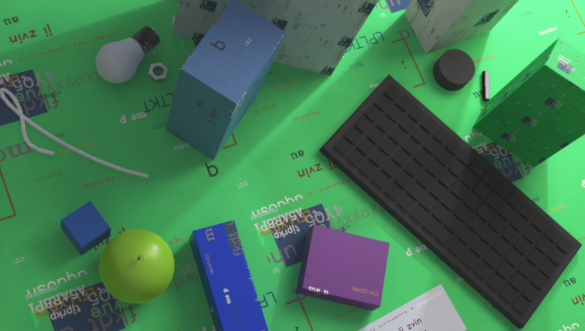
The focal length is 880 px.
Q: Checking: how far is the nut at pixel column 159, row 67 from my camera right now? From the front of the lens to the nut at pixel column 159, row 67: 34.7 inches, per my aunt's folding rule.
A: 34.7 inches, as you mentioned.
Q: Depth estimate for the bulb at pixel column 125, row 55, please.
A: That's 33.1 inches.
